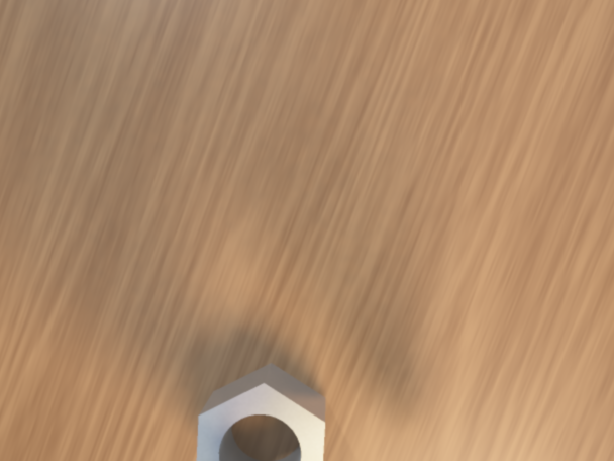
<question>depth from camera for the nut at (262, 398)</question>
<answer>Depth: 0.13 meters.</answer>
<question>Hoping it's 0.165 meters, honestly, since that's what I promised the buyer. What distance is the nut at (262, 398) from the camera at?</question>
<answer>Roughly 0.13 meters from the viewpoint.</answer>
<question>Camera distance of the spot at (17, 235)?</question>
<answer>Around 0.148 meters.</answer>
